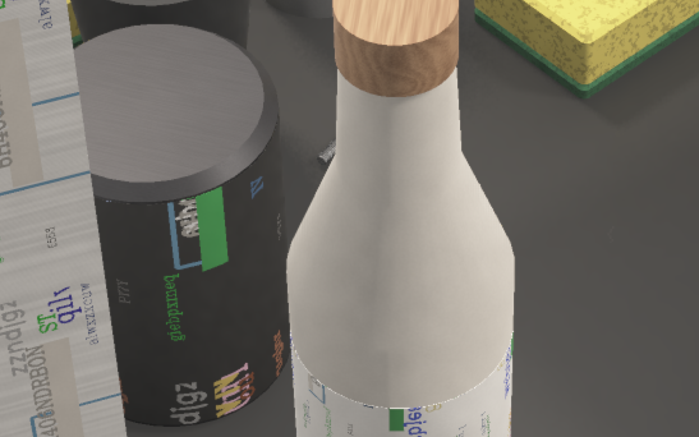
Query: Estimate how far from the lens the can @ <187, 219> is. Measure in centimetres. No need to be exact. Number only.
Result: 79
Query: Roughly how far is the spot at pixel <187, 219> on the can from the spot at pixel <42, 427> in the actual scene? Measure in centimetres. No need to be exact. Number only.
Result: 12
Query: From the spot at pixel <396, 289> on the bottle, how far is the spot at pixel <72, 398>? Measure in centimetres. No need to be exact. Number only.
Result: 9
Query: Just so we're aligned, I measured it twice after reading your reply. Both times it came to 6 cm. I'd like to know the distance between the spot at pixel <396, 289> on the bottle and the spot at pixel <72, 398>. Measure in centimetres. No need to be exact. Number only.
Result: 6
